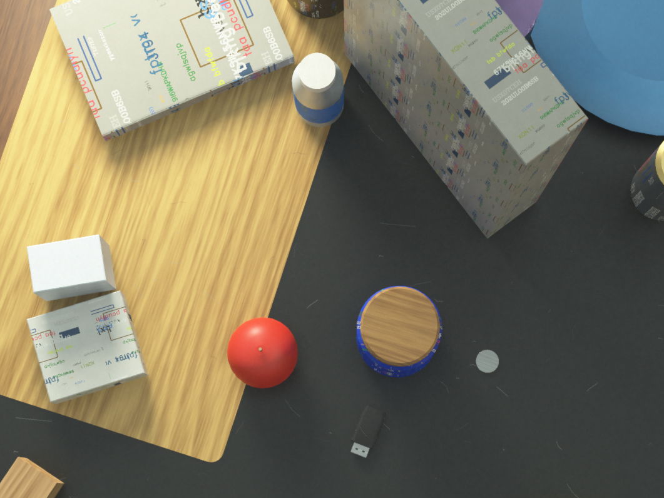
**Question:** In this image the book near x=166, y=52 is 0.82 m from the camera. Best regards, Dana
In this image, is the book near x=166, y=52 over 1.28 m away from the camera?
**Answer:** Nope

